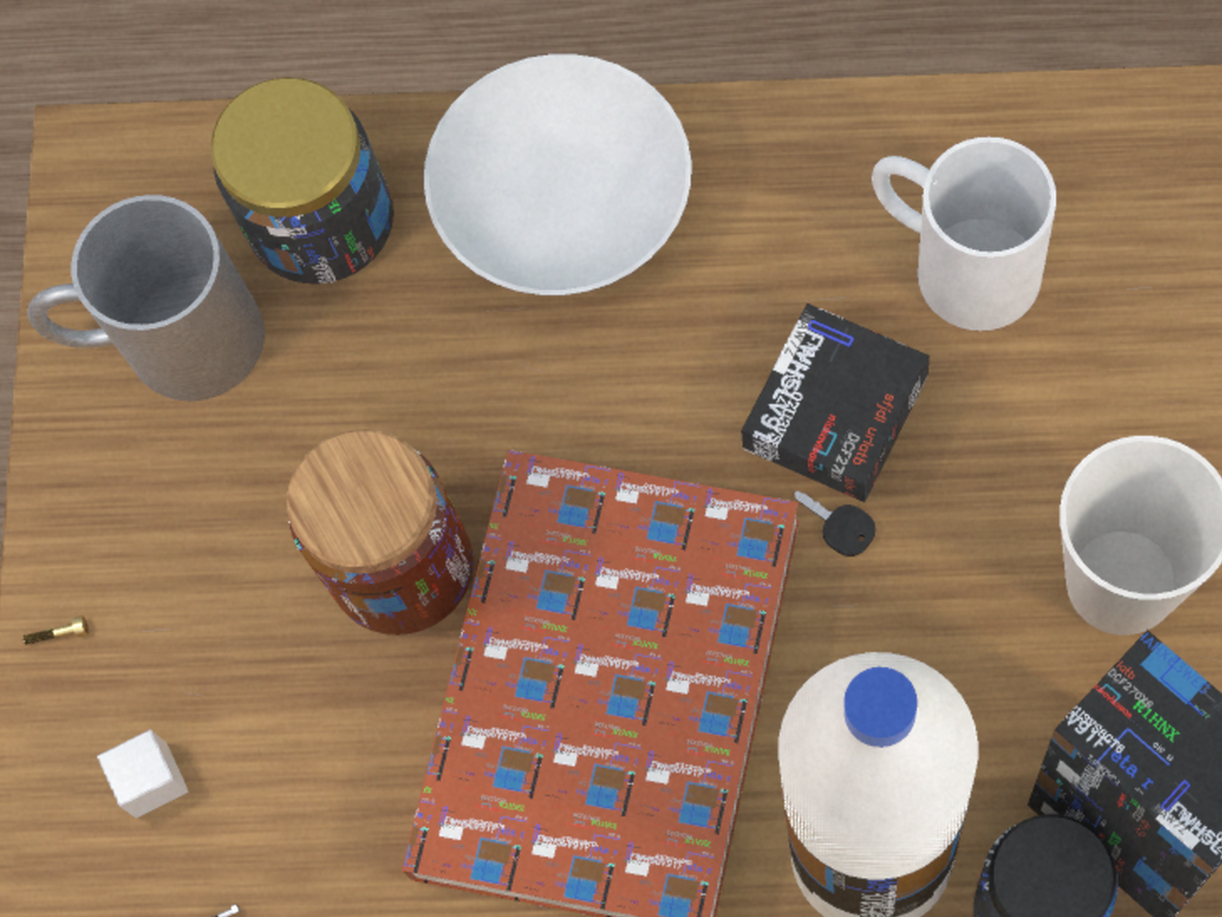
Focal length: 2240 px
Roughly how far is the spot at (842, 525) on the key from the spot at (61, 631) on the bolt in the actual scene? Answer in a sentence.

They're about 0.4 metres apart.

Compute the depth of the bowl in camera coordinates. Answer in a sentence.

That's 1.3 metres.

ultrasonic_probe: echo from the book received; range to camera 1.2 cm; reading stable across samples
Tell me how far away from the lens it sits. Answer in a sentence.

1.2 cm can't be right. It looks like about 1.2 metres.

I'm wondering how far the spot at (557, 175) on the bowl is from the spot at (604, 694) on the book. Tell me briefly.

~0.3 metres

